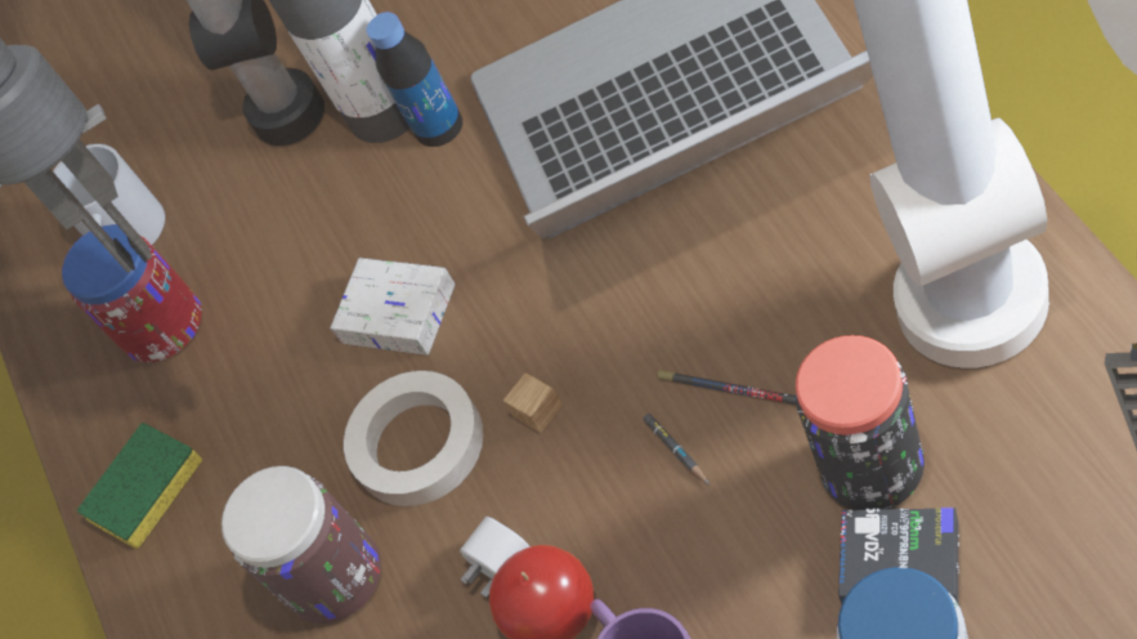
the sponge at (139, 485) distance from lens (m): 1.46
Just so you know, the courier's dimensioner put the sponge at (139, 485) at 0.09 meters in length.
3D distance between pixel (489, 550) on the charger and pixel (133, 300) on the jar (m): 0.38
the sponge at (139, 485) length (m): 0.09
